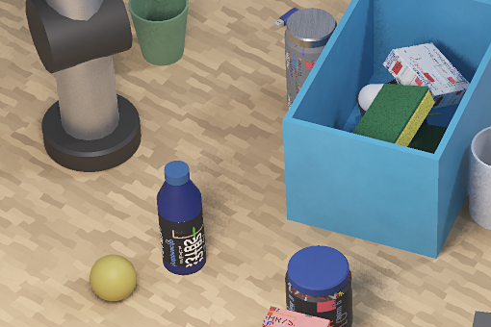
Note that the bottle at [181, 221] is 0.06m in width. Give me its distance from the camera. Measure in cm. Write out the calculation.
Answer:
True size ≈ 6.0 cm (from the question)
Opposite edges: (159, 219), (202, 216)
Size in the image = √((202 − 159)² + (219 − 216)²) = 43 px
Focal length ≈ 2490 px
Distance from the camera = focal length × true size ÷ size in the image = 2490 × 6.0 ÷ 43 = 347.4 cm
